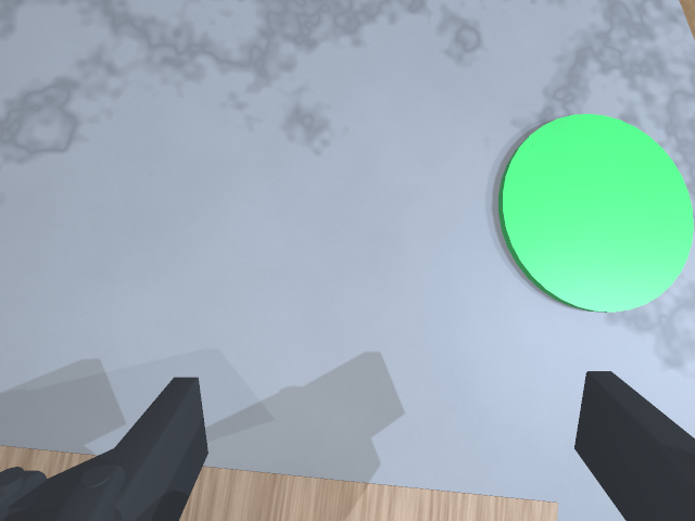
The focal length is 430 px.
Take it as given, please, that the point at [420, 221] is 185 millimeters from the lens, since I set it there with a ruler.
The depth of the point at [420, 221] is 185 millimeters.
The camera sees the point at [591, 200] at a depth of 190 millimeters.
